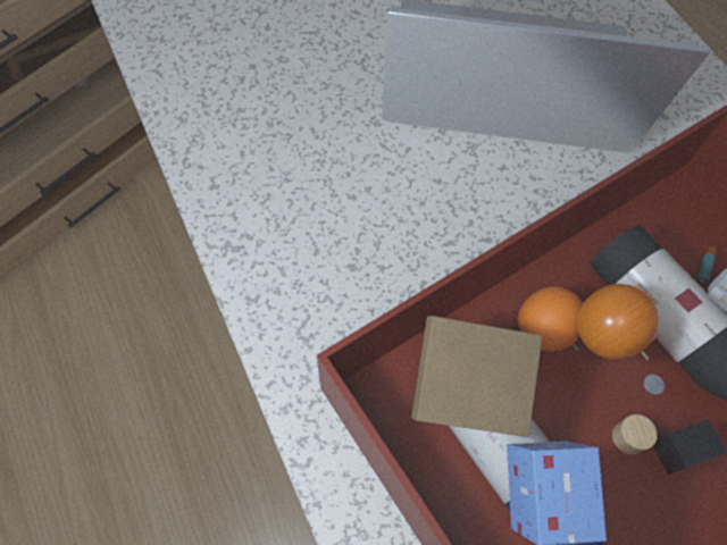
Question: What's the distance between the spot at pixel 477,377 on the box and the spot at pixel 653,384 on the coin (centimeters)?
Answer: Around 26.3 centimeters.

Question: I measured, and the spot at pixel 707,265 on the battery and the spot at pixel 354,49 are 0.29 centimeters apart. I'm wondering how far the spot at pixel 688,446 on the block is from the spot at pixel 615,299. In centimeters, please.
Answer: 18 centimeters

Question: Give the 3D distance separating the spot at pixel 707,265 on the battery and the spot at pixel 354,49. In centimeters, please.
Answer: About 57.9 centimeters, going by the photo. Is 0.29 centimeters a typo?

